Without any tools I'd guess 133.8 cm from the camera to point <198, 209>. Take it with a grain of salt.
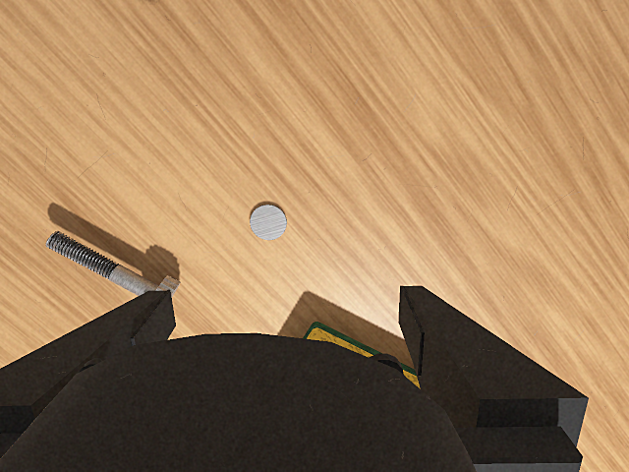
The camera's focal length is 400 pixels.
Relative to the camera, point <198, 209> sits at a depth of 21 cm.
